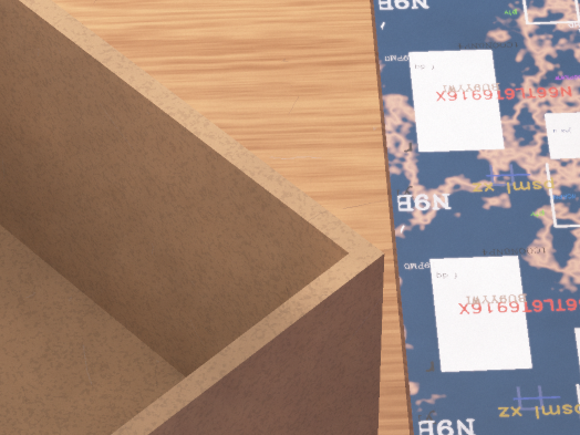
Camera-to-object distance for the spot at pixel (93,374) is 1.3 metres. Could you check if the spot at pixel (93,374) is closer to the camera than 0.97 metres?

No.

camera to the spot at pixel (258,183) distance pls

1.148 metres.

